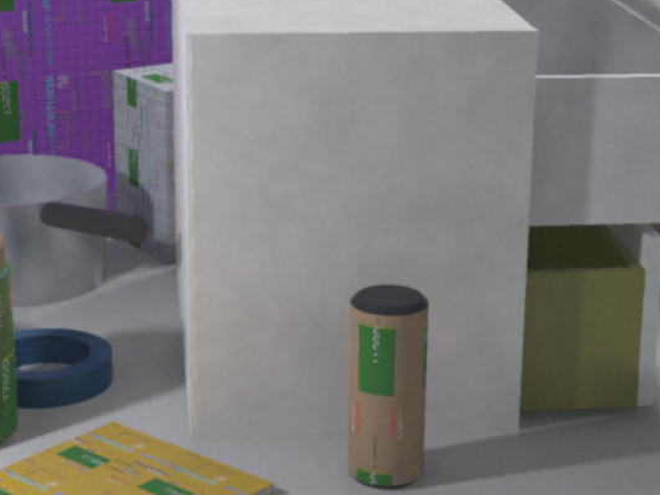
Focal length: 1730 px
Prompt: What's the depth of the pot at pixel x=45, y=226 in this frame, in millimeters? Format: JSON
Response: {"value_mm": 1511}

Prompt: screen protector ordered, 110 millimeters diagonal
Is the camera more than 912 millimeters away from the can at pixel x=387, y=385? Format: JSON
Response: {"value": true}

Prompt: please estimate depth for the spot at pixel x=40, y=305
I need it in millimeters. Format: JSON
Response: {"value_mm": 1533}

